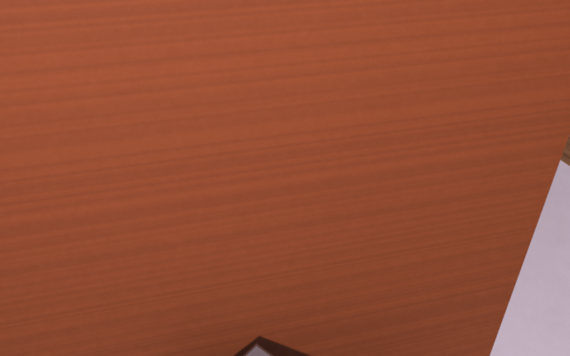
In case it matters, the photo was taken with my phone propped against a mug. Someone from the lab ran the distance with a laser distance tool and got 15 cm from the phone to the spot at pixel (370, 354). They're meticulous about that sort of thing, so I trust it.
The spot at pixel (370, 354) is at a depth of 15 cm.
